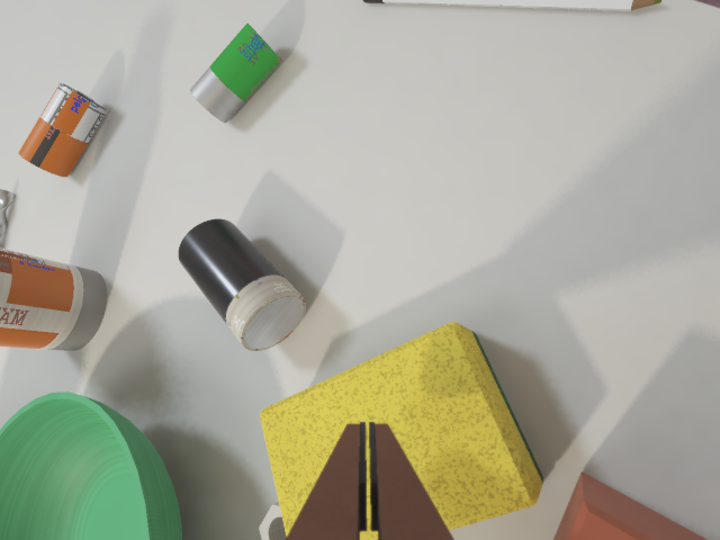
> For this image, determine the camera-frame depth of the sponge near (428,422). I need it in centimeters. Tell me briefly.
Approximately 13 centimetres.
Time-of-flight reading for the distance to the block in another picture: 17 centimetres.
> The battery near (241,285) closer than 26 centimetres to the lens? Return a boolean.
True
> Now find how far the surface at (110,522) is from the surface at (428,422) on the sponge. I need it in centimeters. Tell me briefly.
Looks like 19 centimetres.
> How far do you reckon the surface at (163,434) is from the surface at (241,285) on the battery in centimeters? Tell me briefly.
10 centimetres
